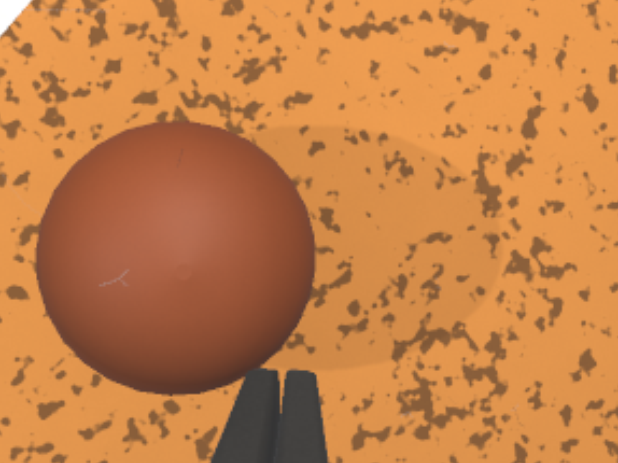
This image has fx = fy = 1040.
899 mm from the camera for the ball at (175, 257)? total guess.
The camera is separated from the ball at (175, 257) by 190 mm.
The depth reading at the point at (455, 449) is 260 mm.
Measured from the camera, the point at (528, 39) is 257 mm away.
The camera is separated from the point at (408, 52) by 252 mm.
